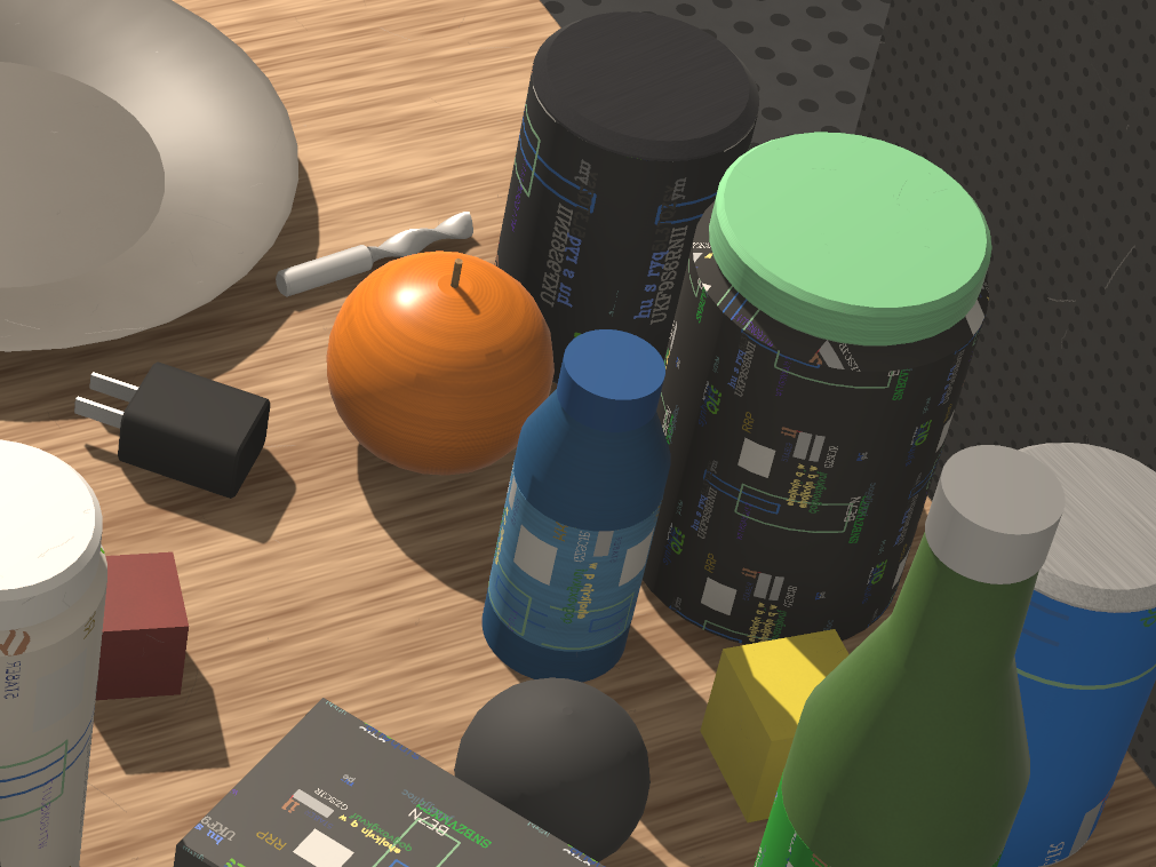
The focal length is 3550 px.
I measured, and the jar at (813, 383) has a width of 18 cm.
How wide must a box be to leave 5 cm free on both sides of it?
28 cm

